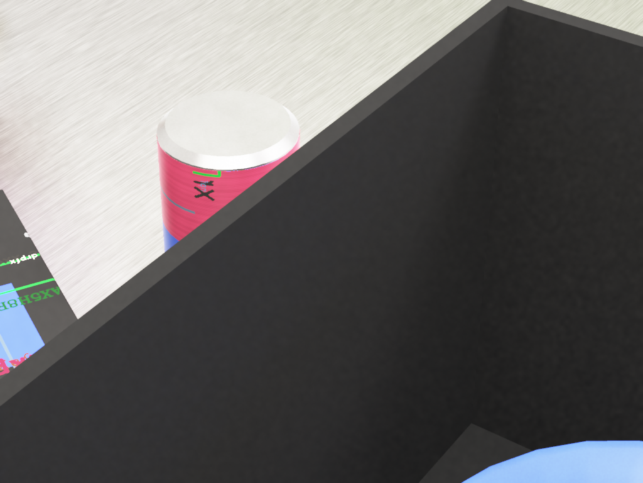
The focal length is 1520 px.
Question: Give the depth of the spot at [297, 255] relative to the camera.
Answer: 51.1 centimetres.

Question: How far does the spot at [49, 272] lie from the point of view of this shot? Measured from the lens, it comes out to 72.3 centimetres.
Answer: 72.3 centimetres.

